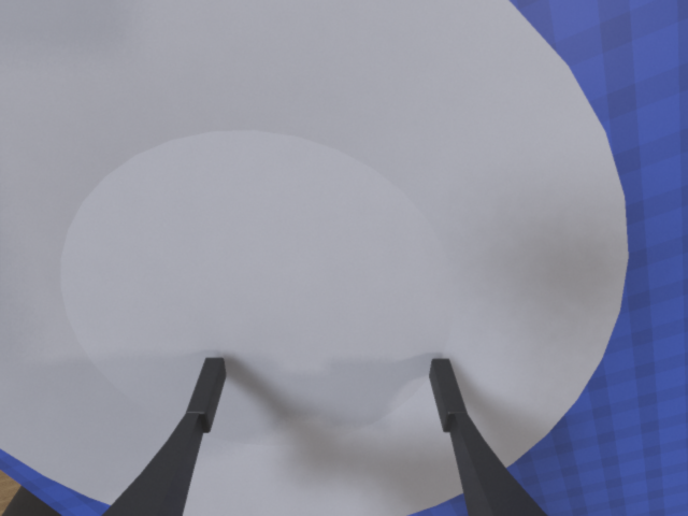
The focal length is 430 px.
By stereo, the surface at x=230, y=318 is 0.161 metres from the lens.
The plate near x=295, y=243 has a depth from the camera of 0.145 metres.
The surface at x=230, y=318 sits 0.161 metres from the camera.
